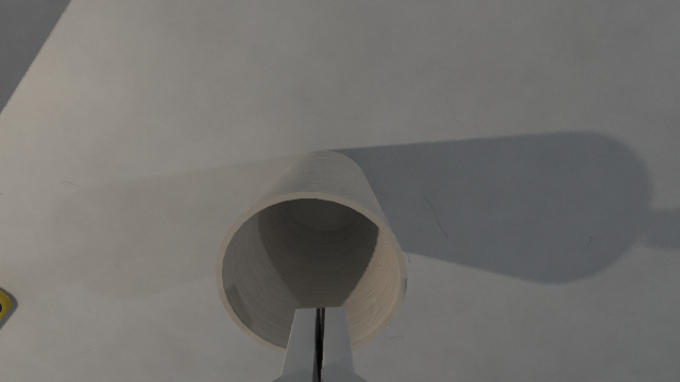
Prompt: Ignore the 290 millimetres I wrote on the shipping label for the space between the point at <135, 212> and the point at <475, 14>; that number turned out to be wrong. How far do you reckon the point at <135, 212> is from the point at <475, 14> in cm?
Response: 26 centimetres

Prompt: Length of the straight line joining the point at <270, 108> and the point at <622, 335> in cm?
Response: 31.4 centimetres

